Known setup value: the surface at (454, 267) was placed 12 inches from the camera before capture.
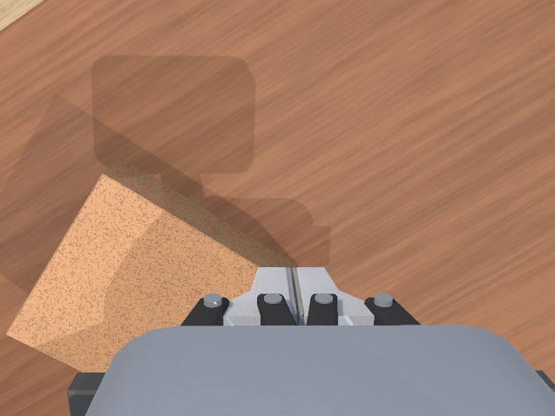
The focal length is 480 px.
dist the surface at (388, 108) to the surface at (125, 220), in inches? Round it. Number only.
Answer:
6
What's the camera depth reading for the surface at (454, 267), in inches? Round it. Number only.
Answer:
12
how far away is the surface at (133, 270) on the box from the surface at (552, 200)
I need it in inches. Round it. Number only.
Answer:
10
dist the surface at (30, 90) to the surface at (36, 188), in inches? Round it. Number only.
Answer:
2
